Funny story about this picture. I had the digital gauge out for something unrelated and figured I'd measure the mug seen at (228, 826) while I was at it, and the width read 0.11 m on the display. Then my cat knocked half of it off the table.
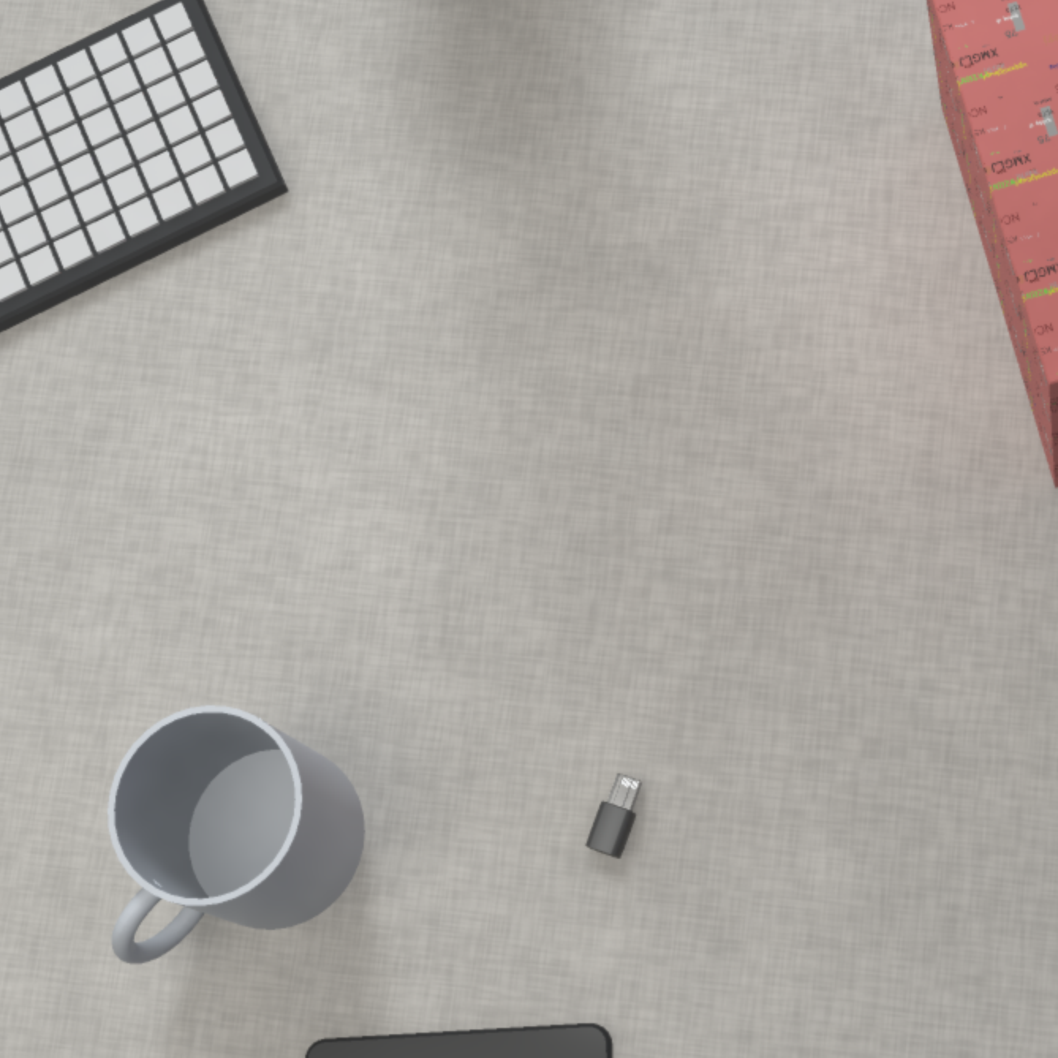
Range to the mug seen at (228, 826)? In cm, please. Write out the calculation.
True size ~ 11.0 cm (as stated)
Edges: (114, 848), (354, 790)
Size in the image = sqrt((354 - 114)**2 + (848 - 790)**2) = 247 px
Focal length ~ 2590 px
Distance = focal length * true size / size in the image = 2590 * 11.0 / 247 = 115.3 cm
